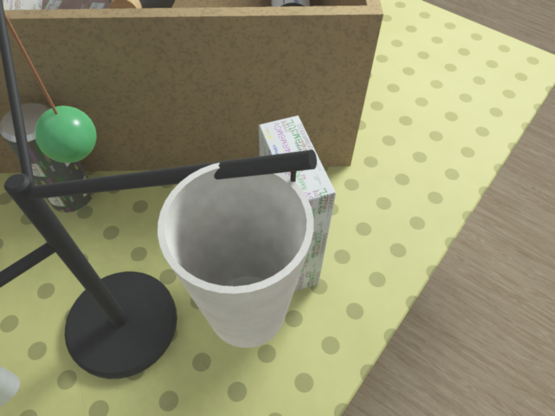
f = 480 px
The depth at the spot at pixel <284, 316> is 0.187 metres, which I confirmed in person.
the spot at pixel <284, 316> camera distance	0.187 metres
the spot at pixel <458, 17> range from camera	0.565 metres
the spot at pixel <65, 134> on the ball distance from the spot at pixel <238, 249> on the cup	0.169 metres
